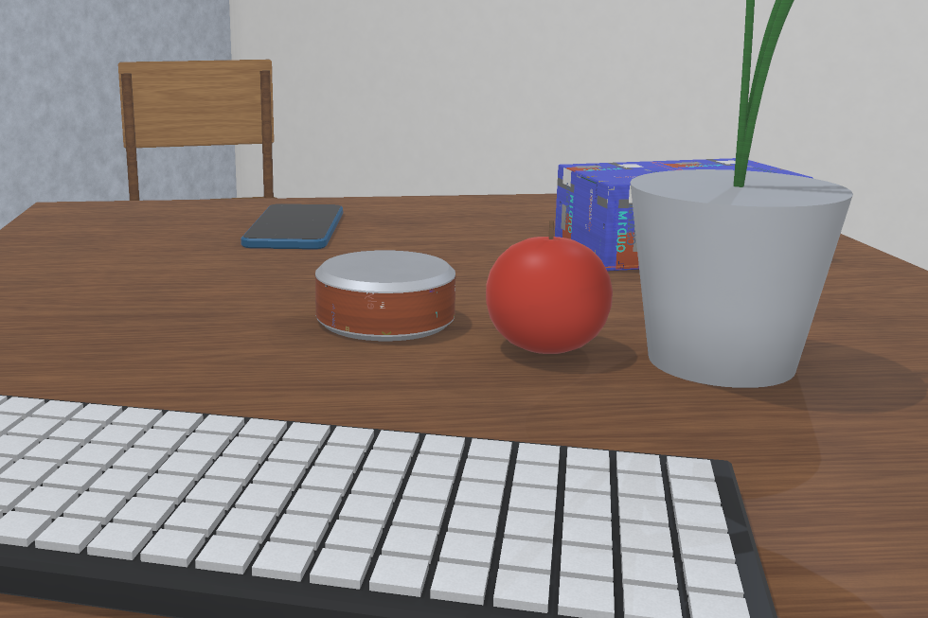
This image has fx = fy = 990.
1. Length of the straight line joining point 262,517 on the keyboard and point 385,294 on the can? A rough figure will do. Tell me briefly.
They're about 9 in apart.
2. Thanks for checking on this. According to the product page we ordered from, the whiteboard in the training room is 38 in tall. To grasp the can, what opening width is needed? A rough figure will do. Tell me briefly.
3 in wide.
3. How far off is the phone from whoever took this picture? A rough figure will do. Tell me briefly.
Approximately 33 in.
